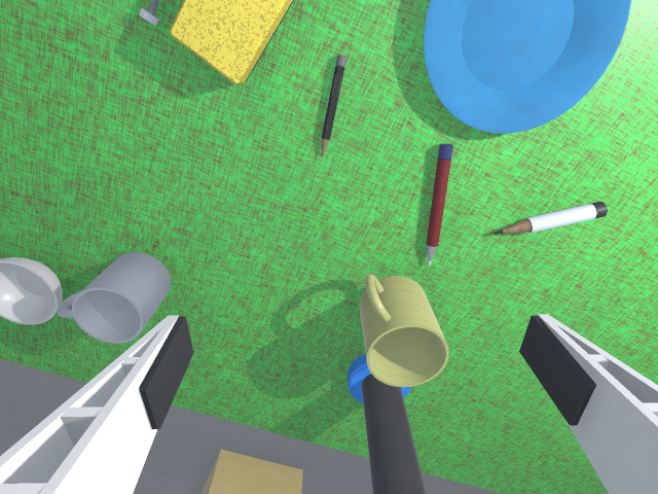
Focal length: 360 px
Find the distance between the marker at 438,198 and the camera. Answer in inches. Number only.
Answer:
15.2
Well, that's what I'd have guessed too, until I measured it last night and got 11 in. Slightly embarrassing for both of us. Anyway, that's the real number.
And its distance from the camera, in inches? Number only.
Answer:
11
